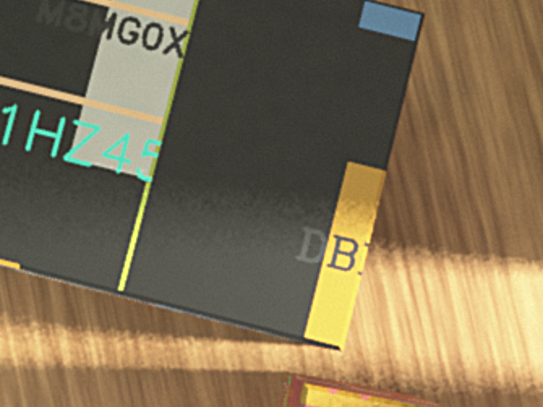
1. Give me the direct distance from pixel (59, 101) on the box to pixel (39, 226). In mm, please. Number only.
23
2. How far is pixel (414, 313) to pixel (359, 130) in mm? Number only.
83
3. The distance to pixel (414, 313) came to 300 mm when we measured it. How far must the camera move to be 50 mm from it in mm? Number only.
250
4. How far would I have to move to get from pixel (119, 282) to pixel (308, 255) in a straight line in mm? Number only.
34
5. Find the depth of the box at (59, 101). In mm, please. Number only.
227
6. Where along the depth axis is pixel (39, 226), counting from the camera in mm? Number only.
225
